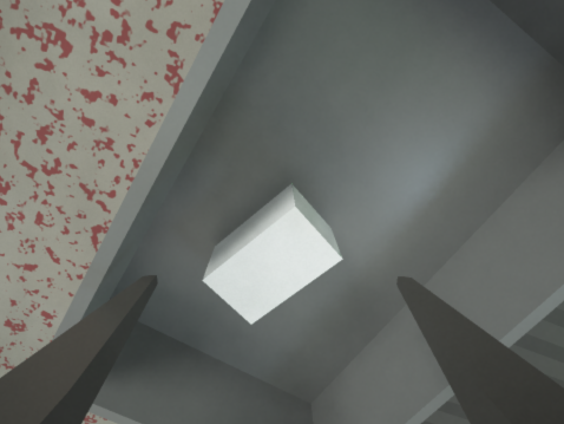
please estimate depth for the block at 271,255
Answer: About 145 millimeters.
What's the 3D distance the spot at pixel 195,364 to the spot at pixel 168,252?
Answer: About 71 millimeters.
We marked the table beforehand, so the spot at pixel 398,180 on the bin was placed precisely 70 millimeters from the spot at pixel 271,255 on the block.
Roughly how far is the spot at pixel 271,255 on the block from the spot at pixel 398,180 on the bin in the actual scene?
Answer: 70 millimeters.
